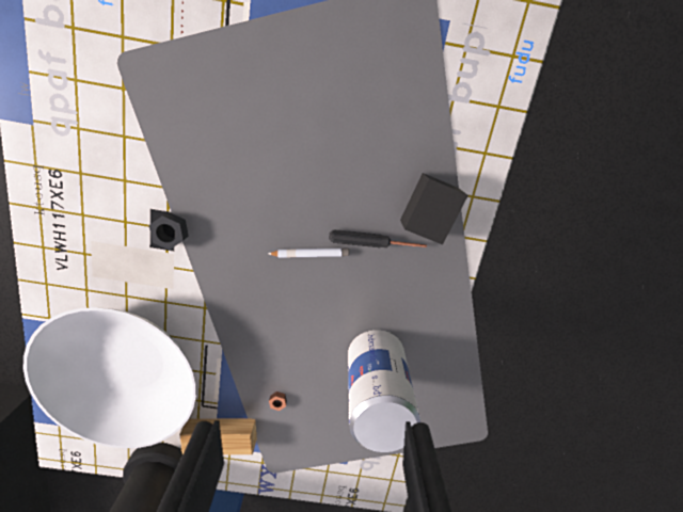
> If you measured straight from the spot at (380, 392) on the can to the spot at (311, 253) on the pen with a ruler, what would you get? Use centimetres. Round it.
16 centimetres.
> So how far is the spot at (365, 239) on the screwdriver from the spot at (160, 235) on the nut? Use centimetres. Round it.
21 centimetres.
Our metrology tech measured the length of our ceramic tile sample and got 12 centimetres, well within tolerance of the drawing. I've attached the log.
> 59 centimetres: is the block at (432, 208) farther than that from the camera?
No.
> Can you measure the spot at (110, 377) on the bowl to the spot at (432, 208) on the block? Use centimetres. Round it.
43 centimetres.
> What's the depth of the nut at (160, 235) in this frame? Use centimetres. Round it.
43 centimetres.
